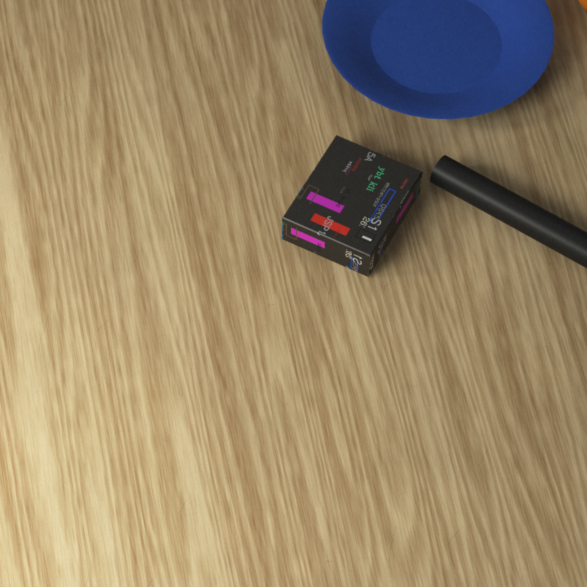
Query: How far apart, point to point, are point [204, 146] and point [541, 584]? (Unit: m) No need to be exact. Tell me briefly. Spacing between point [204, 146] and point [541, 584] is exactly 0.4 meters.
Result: No need to estimate: it's 0.4 meters.
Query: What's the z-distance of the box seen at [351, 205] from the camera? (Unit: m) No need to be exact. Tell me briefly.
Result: 1.5 meters from the camera.
